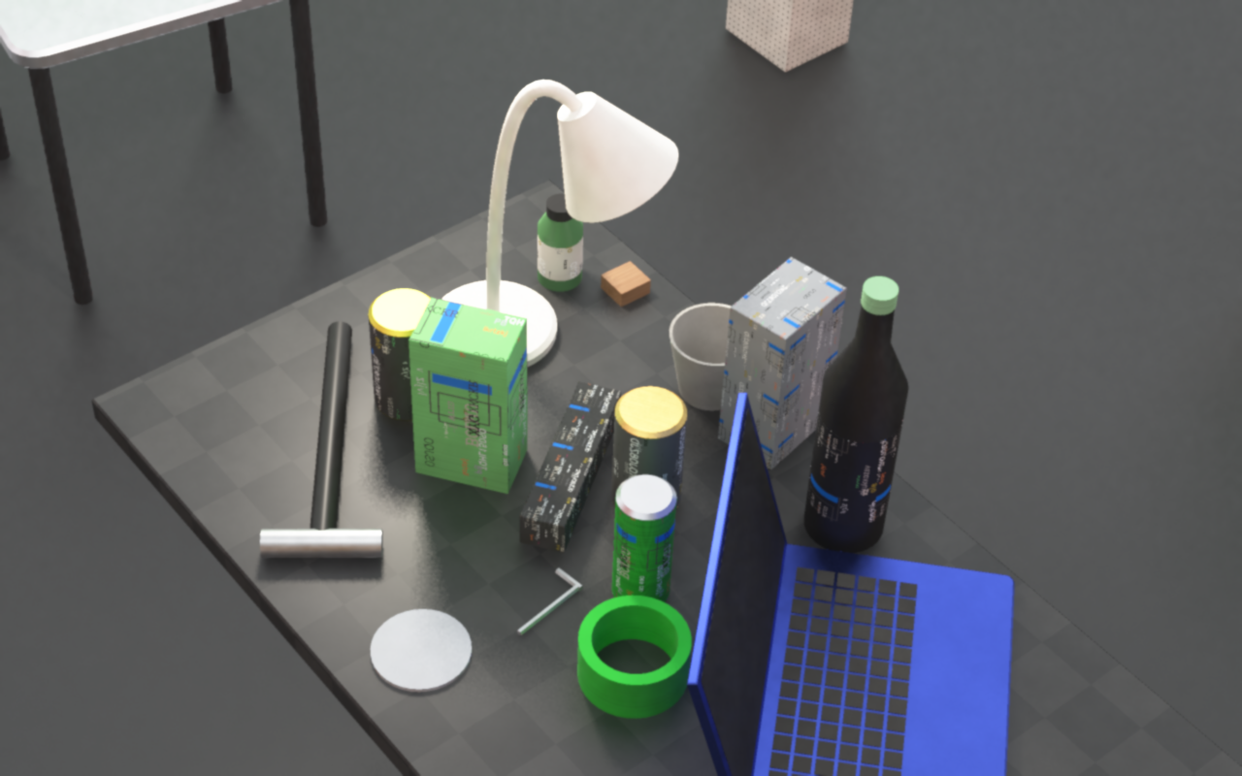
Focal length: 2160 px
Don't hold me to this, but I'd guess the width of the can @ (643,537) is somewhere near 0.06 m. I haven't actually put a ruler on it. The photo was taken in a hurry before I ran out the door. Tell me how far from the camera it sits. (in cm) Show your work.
True size ≈ 5.2 cm
Edge pixels: (614, 535), (673, 539)
Size in pixels = √((673 - 614)² + (539 - 535)²) = 59 px
Distance = focal length × true size / size in pixels = 2160 × 5.2 / 59 = 190.4 cm
